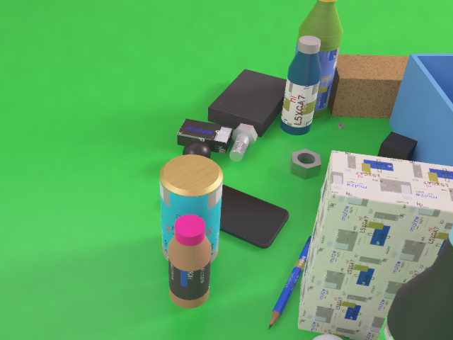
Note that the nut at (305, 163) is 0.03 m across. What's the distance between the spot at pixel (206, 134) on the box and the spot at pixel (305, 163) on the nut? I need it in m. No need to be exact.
0.11 m

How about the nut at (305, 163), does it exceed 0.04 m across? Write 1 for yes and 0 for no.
0

